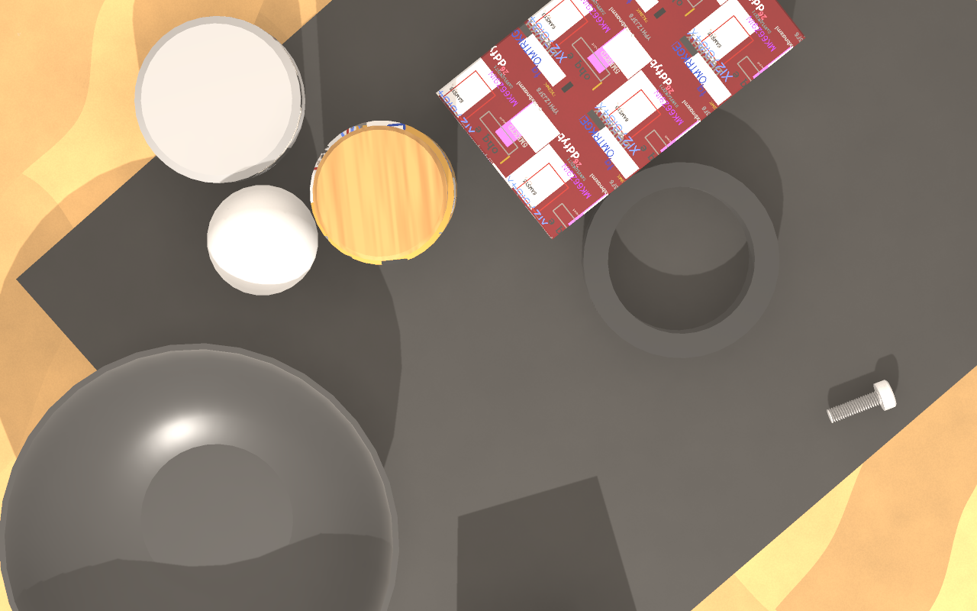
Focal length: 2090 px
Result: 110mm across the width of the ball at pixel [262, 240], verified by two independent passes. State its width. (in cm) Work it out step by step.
Actual span = 11.0 cm, as given
Answer: 11.0 cm
